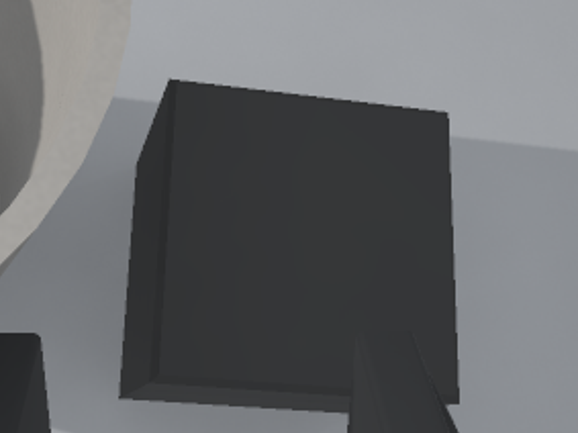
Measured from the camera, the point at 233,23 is 18.7 cm away.
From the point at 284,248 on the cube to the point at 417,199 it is 2.3 cm.
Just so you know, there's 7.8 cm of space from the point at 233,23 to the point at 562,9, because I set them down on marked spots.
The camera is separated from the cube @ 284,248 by 12.8 cm.
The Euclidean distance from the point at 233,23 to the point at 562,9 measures 7.8 cm.
